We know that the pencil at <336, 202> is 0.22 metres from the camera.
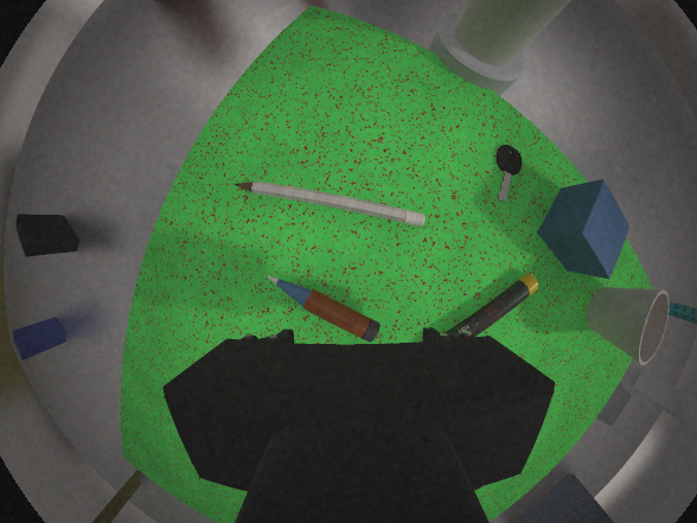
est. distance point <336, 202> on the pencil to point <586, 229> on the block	0.232 metres
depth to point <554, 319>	0.233 metres
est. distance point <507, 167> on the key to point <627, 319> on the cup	0.226 metres
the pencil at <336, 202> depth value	0.22 metres
